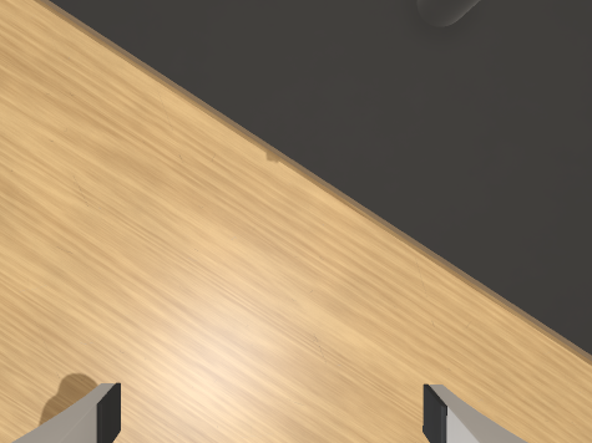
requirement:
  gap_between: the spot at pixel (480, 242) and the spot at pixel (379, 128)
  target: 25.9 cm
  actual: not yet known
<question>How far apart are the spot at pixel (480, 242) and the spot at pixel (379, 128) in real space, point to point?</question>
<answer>30.2 cm</answer>
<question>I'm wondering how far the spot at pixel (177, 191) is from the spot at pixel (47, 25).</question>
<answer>12.1 cm</answer>
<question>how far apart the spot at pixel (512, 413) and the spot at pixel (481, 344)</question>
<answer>4.9 cm</answer>
